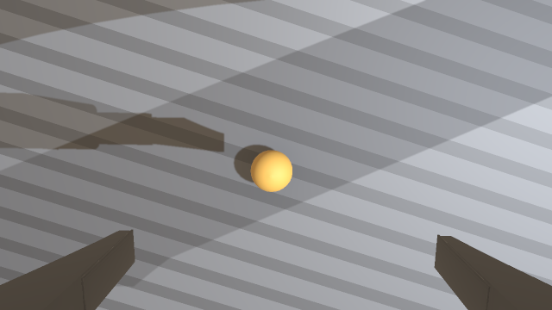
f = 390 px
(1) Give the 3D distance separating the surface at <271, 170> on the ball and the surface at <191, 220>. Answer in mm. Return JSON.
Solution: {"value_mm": 77}
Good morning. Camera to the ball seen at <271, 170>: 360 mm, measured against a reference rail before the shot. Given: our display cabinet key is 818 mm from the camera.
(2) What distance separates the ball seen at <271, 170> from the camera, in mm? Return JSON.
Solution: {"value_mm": 360}
